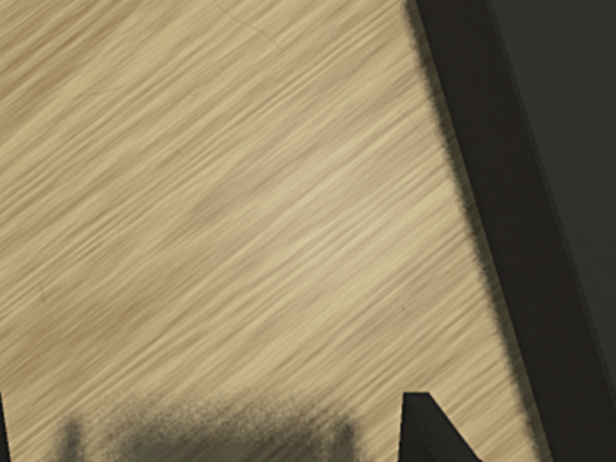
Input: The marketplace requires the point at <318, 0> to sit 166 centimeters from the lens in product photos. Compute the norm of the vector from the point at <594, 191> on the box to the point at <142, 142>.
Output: 12 centimeters
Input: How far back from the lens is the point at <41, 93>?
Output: 17 centimeters
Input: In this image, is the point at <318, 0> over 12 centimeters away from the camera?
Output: Yes
